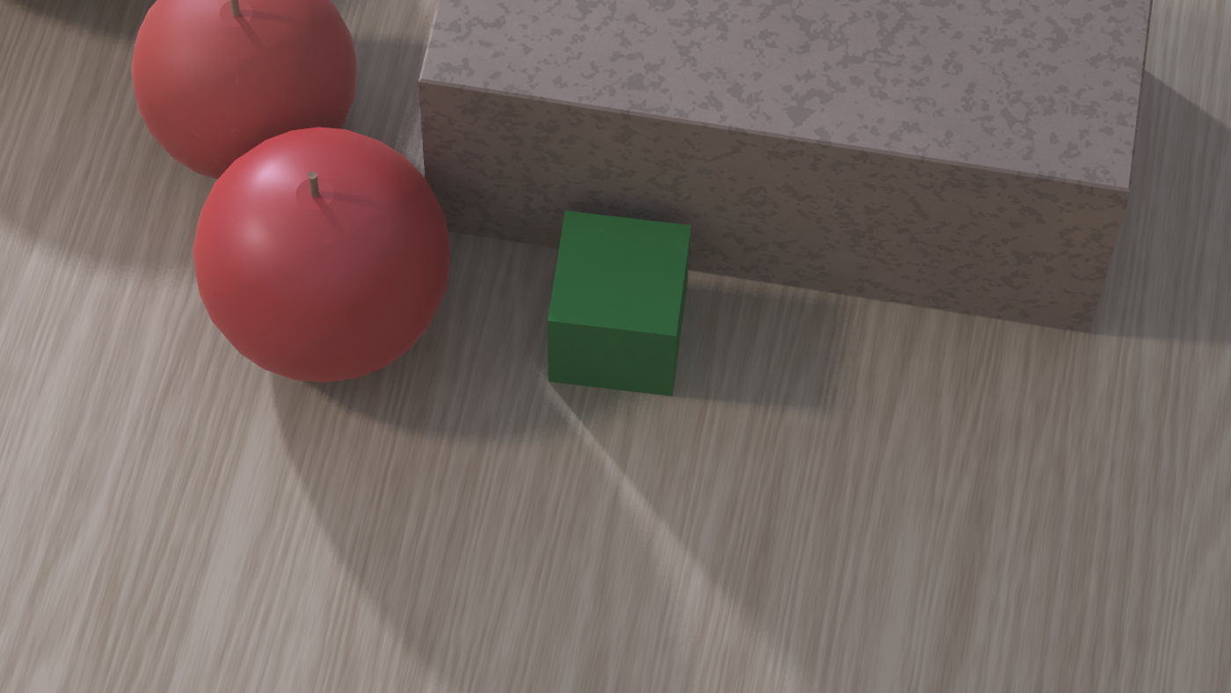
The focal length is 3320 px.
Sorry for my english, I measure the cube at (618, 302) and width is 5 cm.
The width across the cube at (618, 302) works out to 5 cm.
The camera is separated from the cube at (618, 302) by 126 cm.
